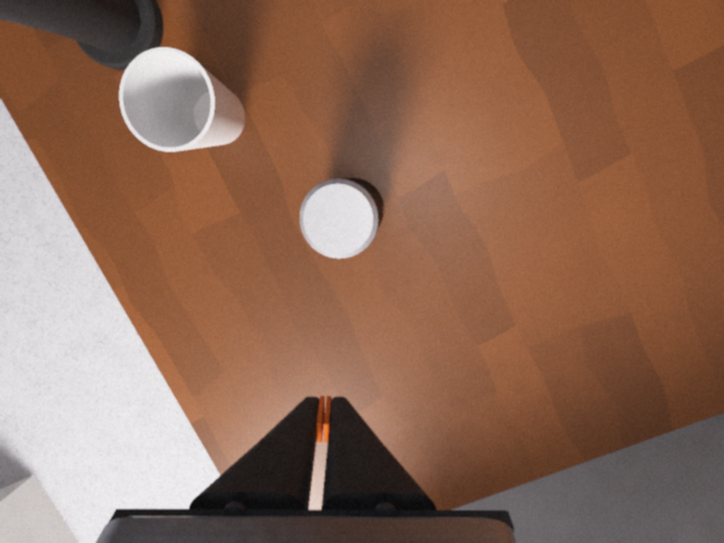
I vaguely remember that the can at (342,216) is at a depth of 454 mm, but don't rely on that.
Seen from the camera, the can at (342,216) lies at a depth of 388 mm.
